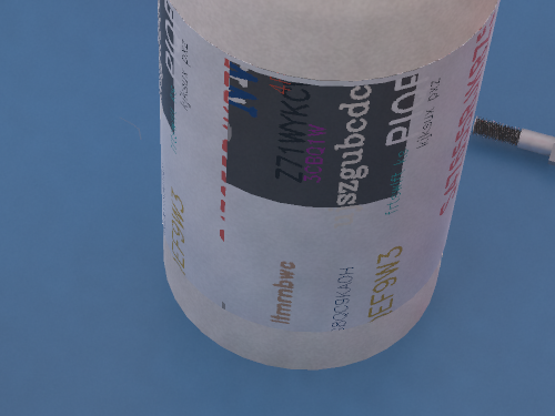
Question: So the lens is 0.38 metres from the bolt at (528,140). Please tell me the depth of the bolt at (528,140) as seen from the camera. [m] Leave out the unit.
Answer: 0.38

